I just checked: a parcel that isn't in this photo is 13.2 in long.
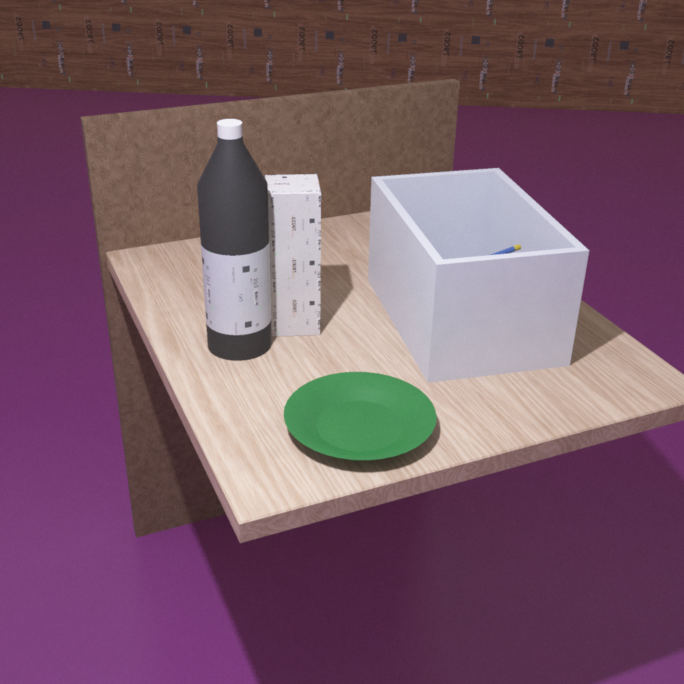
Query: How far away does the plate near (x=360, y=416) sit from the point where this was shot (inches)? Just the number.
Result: 44.2
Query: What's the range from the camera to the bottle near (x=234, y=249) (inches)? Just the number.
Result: 45.3
